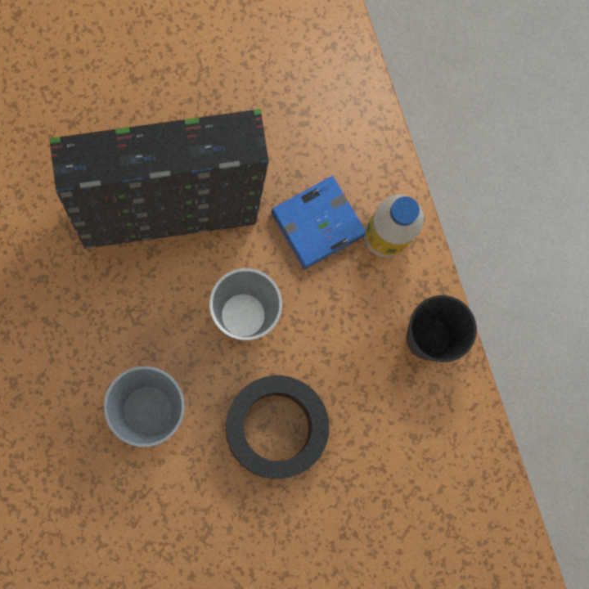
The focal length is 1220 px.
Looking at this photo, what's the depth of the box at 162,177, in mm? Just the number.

1165

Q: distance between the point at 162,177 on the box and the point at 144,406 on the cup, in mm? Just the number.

343

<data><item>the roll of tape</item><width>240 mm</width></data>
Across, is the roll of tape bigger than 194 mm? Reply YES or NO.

YES

